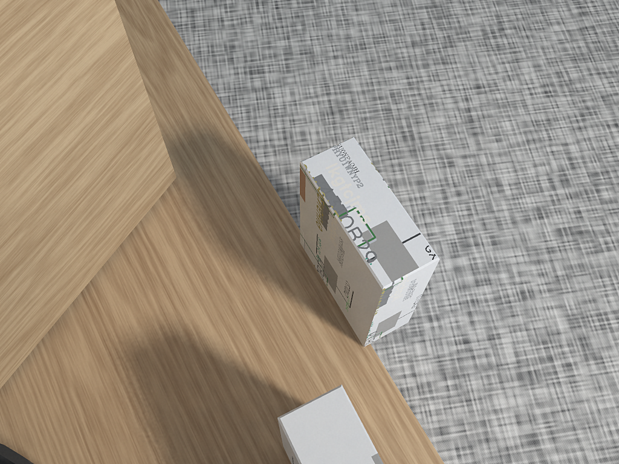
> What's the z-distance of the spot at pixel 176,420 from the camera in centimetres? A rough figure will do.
approx. 32 centimeters
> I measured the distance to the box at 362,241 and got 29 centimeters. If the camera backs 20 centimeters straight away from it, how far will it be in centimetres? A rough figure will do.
49 centimeters
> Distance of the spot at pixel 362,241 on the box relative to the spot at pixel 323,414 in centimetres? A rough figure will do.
approx. 8 centimeters
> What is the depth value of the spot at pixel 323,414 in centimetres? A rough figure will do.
approx. 26 centimeters
